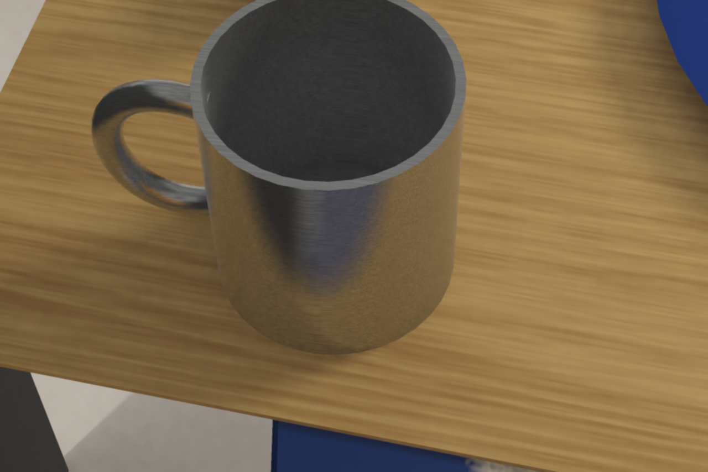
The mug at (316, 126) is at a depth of 48.4 centimeters.
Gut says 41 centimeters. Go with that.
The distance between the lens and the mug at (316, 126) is 48.4 centimeters.
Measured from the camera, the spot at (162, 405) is 147.2 centimeters away.
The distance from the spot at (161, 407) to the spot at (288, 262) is 107.9 centimeters.
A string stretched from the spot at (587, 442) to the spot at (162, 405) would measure 107.4 centimeters.
